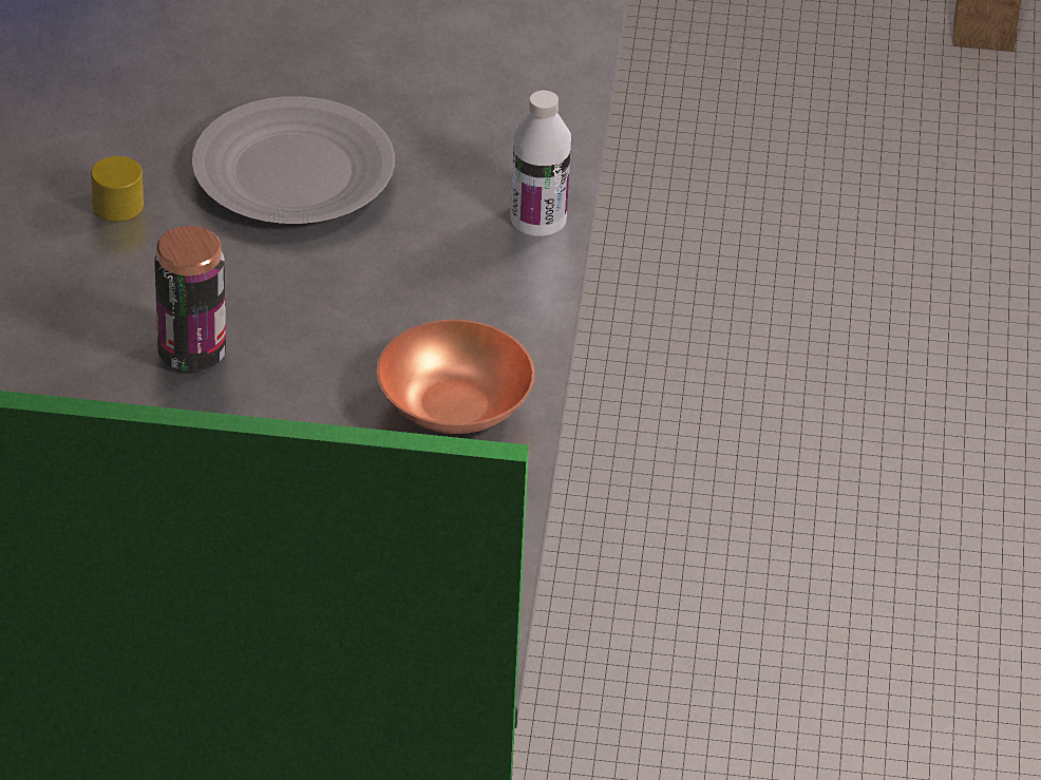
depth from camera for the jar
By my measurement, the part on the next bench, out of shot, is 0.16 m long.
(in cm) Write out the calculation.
Real span ≈ 15.2 cm
Edges: (188, 226), (191, 370)
Span in pixels = sqrt((191 - 188)^2 + (370 - 226)^2) = 144 px
Focal length ≈ 3870 px
Depth = focal length * real span / span in pixels = 3870 * 15.2 / 144 = 408.5 cm
